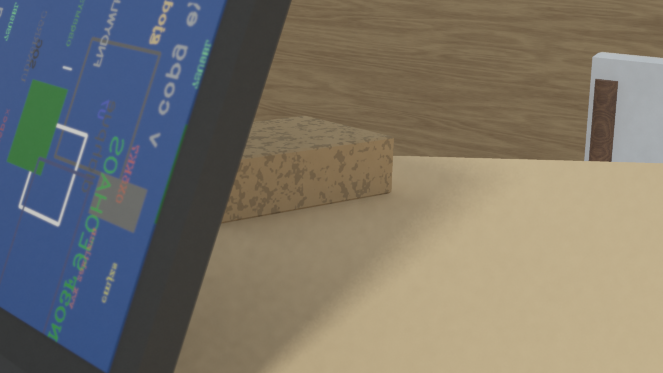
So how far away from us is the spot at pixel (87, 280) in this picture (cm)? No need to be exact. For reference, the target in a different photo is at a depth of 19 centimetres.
25

